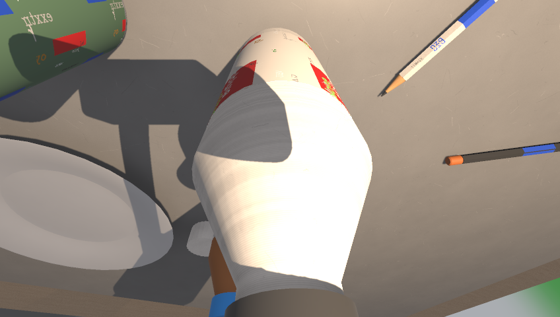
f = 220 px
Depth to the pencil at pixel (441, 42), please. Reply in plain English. The depth is 161 millimeters.
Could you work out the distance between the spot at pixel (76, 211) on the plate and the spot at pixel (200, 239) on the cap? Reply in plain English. 155 millimeters
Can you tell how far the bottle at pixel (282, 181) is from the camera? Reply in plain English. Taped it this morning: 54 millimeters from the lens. That's 54 millimeters.
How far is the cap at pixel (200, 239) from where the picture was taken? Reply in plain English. The camera is 283 millimeters from the cap at pixel (200, 239).
